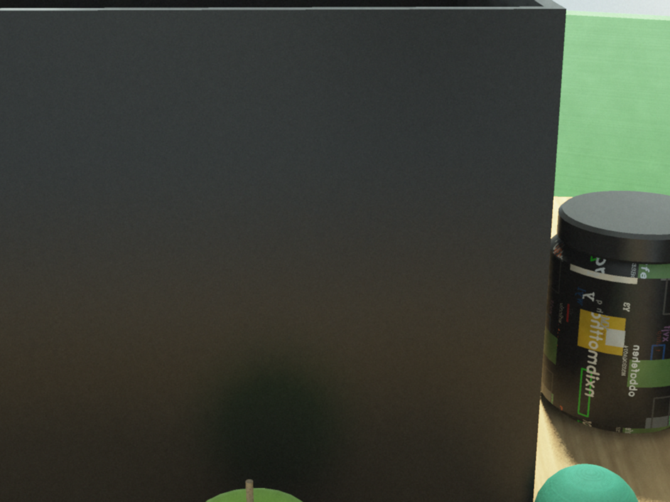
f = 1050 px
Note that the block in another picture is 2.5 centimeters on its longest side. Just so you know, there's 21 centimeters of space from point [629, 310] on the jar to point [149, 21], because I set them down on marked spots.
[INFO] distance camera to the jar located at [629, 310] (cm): 39
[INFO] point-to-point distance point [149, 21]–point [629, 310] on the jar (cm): 21
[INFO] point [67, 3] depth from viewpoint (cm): 51
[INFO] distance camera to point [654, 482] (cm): 38
